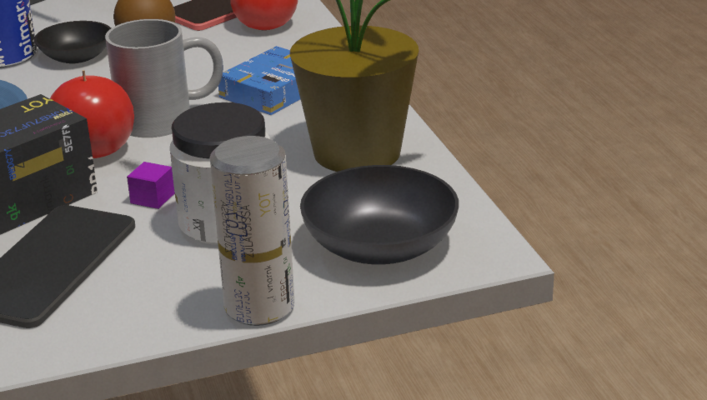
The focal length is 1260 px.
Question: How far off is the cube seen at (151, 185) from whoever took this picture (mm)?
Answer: 1070mm

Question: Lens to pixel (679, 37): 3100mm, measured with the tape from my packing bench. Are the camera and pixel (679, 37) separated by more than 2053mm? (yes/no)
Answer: yes

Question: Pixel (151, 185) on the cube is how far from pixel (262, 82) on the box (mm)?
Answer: 211mm

